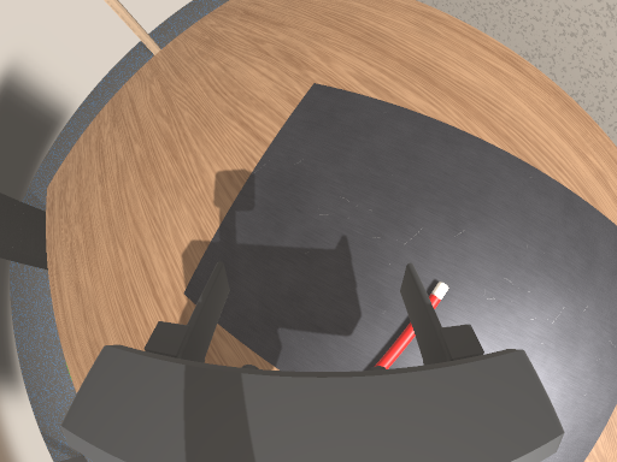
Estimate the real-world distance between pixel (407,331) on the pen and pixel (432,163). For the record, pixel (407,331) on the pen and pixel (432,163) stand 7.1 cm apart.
Straight line: 7.1 cm.

